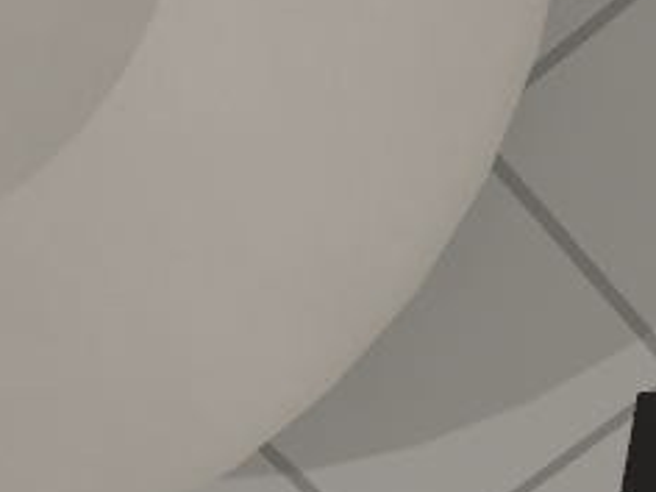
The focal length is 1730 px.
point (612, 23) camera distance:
20.1 cm
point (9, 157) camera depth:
19.2 cm
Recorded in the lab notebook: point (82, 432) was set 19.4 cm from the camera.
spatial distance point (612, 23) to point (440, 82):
3 cm
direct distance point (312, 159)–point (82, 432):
4.1 cm
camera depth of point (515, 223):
20.9 cm
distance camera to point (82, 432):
19.4 cm
